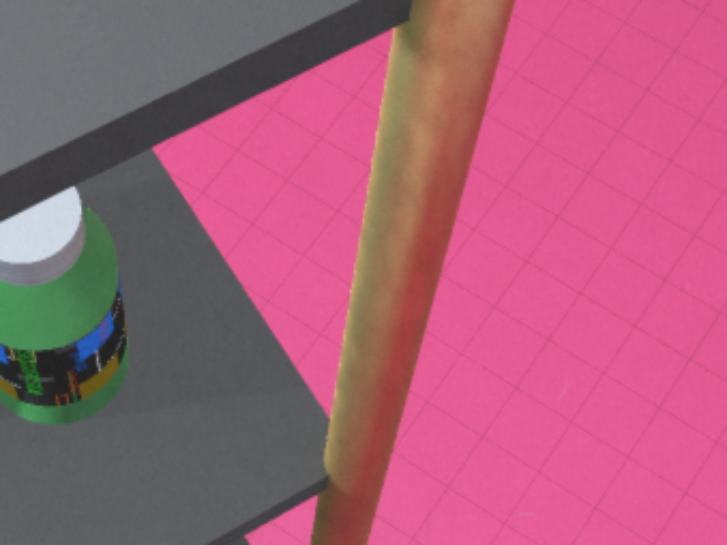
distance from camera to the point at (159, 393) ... 49.2 cm
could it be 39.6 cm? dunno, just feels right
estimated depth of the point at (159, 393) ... 49.2 cm
